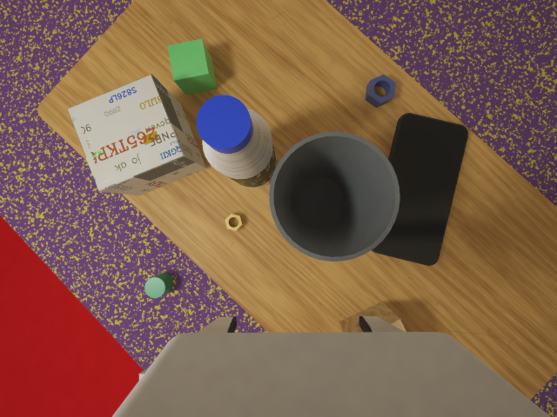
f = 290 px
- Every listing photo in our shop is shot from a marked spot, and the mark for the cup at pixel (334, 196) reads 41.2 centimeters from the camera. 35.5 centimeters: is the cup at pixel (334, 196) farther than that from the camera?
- yes
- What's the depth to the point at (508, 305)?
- approximately 40.9 centimeters
